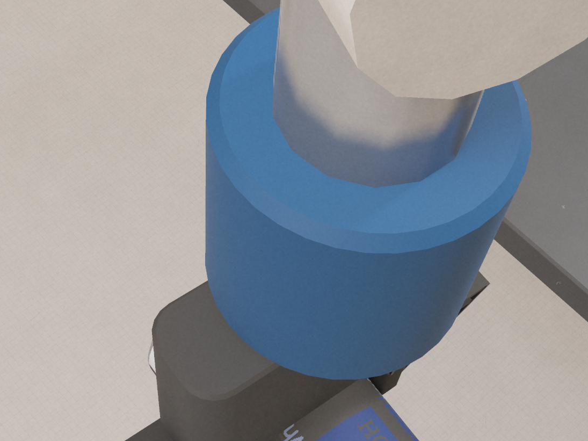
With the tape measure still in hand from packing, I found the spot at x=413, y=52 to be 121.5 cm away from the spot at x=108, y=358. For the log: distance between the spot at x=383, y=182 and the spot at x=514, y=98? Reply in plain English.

A string stretched from the spot at x=383, y=182 to the spot at x=514, y=98 would measure 3.4 cm.

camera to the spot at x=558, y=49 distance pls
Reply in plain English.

The camera is separated from the spot at x=558, y=49 by 14.5 cm.

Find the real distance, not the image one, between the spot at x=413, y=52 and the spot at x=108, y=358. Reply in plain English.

A string stretched from the spot at x=413, y=52 to the spot at x=108, y=358 would measure 121.5 cm.

